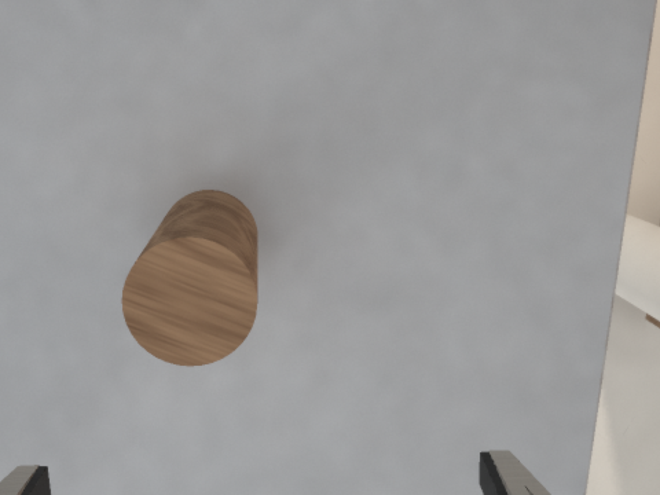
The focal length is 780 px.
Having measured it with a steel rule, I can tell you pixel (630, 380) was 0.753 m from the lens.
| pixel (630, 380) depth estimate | 0.753 m |
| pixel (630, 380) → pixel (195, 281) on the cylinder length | 0.679 m |
